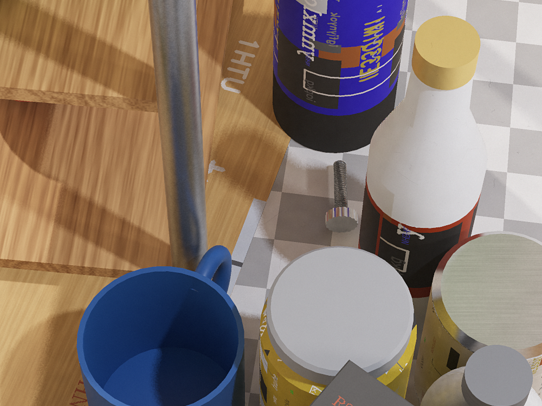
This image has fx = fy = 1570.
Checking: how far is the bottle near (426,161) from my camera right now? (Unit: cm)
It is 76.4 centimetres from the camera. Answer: 76.4 centimetres.
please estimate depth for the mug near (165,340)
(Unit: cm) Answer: 87.8 centimetres.
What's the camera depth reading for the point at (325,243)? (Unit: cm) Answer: 92.8 centimetres.
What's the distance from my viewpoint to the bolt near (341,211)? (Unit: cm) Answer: 91.7 centimetres.
